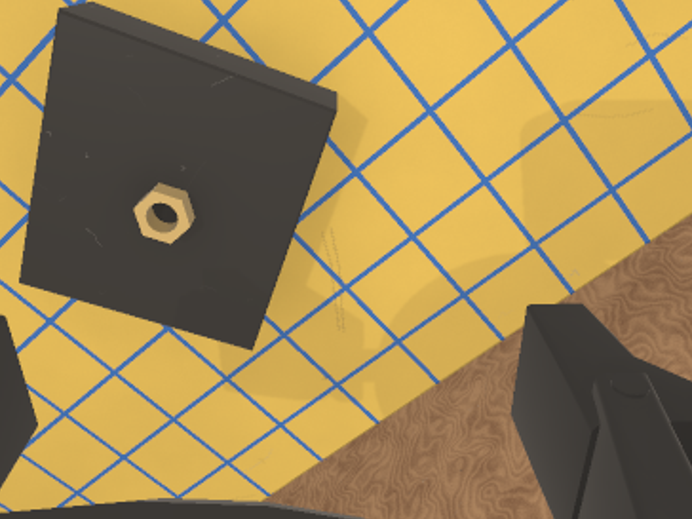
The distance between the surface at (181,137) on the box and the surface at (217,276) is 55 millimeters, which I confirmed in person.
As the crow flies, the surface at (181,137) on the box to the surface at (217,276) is 55 millimeters.
